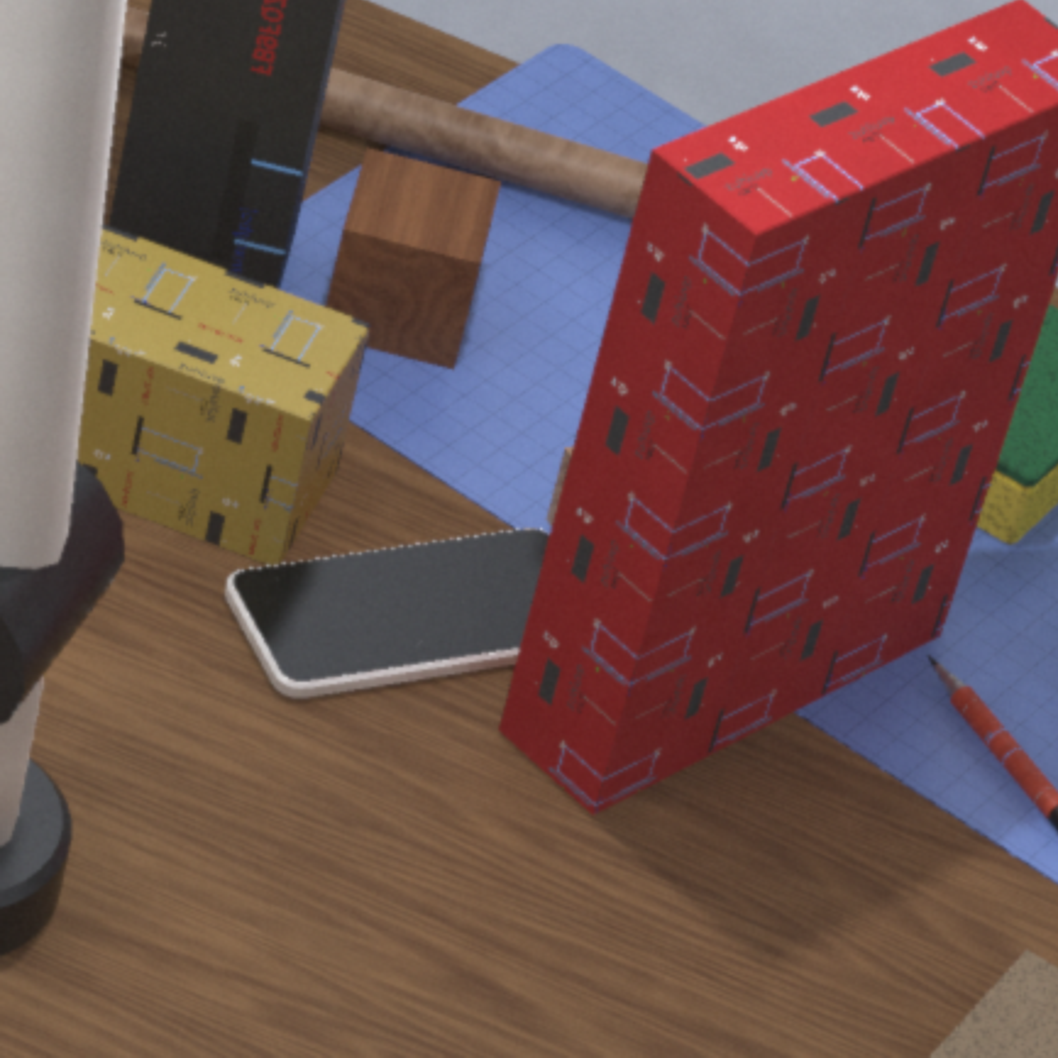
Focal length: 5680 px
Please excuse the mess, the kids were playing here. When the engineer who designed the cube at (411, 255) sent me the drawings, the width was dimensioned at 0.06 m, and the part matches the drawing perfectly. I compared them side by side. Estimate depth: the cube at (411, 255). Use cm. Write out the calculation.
Real size = 6.0 cm (from the question)
Edge pixels: (340, 241), (477, 275)
Size in the image = √((477 - 340)² + (275 - 241)²) = 141 px
Depth = focal length × real size / size in the image = 5680 × 6.0 / 141 = 241.7 cm
